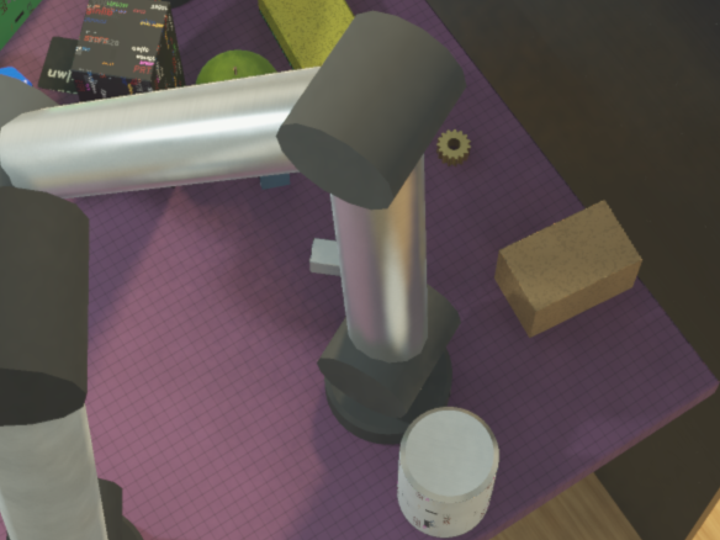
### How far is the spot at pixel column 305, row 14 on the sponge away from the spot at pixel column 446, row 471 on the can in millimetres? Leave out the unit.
456

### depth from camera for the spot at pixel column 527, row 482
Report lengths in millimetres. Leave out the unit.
1400

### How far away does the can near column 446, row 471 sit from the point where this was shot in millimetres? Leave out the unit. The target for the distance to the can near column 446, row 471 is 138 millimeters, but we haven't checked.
1290

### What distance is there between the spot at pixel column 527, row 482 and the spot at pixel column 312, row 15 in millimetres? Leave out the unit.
450

